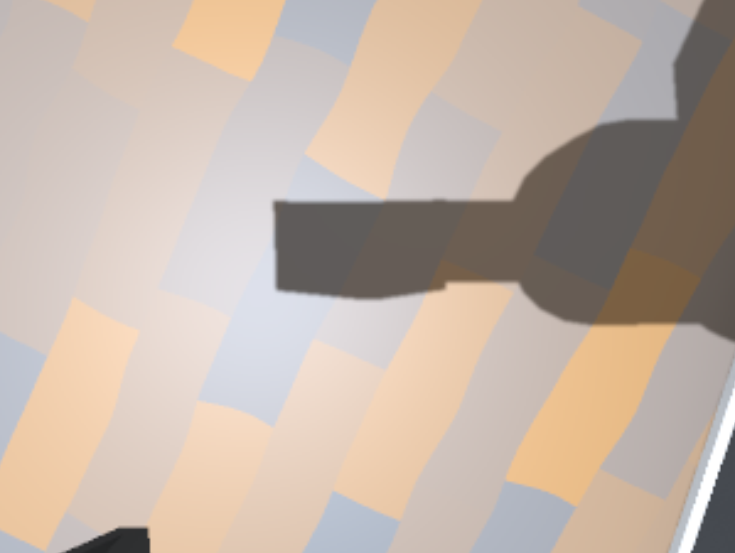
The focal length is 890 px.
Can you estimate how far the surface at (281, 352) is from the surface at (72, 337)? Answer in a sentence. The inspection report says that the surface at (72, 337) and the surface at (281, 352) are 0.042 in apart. About 1.8 in, going by the photo. Is 0.042 in a typo?
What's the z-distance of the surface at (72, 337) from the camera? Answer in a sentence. That's 7.8 in.
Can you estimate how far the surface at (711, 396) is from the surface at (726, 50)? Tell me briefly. 2.9 in
